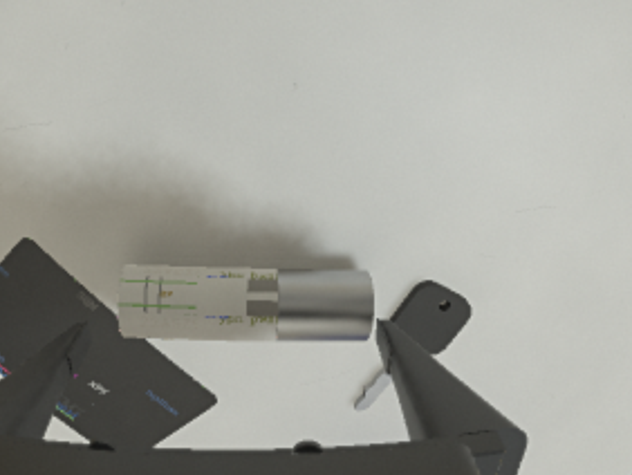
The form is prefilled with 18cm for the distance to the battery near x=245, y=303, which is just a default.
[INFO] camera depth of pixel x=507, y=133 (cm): 14.9
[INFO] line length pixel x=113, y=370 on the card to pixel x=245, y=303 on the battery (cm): 6.2
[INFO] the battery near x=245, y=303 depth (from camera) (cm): 14
